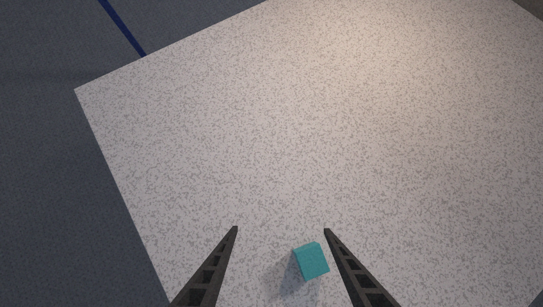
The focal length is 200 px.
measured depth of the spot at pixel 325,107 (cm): 45.3
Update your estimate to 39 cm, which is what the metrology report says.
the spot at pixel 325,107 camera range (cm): 39
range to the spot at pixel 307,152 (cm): 36
